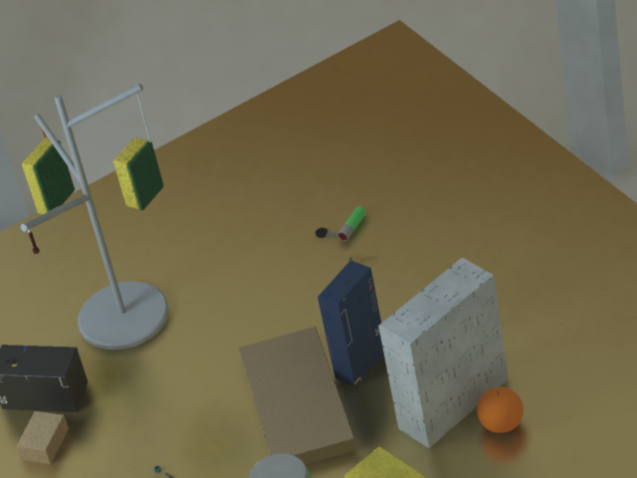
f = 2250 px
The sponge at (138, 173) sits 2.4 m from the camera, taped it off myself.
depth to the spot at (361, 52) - 2.9 m
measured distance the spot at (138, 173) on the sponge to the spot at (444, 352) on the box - 0.4 m
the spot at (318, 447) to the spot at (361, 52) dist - 0.7 m
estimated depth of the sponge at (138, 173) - 2.4 m
